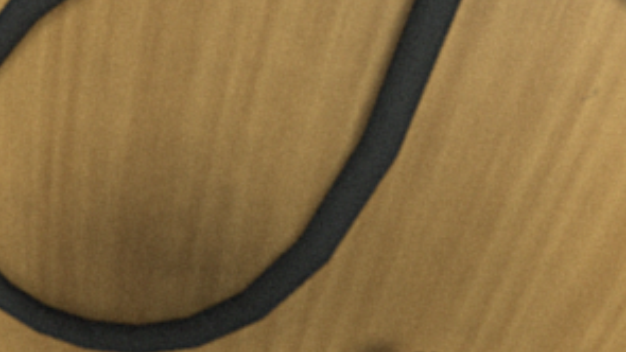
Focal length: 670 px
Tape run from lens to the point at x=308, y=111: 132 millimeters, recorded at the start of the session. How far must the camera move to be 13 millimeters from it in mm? 119
